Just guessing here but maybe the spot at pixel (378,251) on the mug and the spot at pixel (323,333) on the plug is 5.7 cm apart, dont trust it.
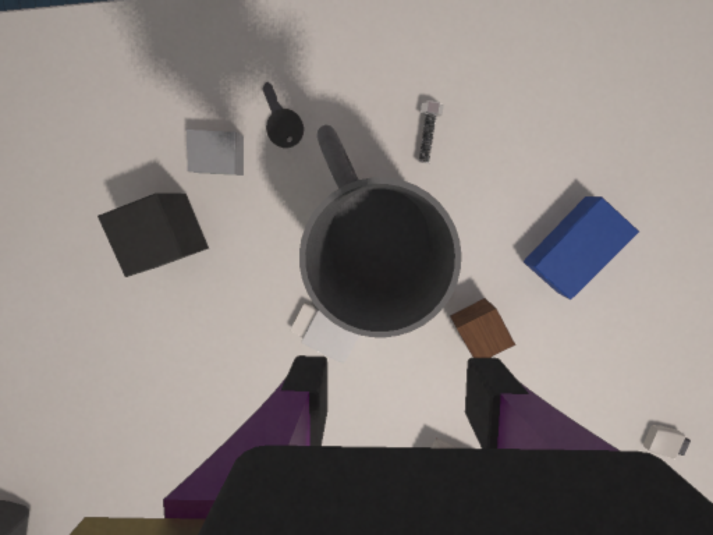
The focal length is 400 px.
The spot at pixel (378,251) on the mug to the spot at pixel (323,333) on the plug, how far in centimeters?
7.1 cm
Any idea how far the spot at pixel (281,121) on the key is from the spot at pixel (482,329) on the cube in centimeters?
19.4 cm
